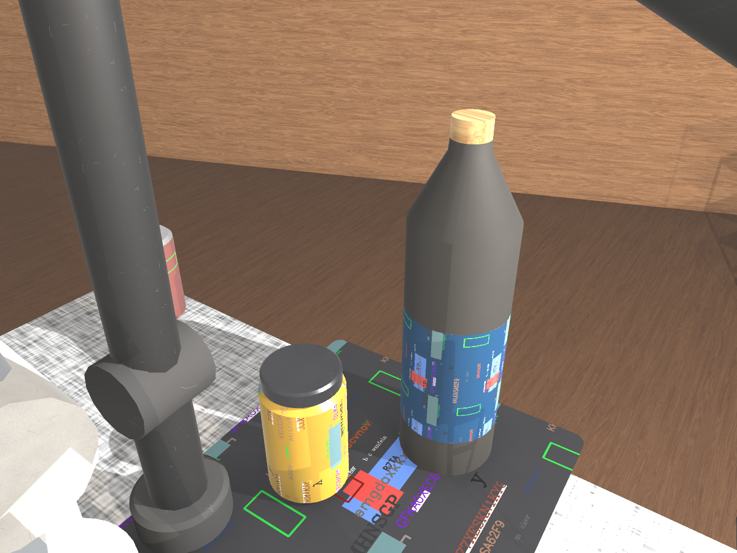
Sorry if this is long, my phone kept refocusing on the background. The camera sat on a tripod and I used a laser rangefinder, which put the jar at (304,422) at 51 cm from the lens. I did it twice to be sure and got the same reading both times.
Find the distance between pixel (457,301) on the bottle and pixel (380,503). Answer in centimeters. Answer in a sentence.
It comes to 22 cm.
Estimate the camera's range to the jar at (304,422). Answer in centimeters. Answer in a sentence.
The depth is 51 cm.
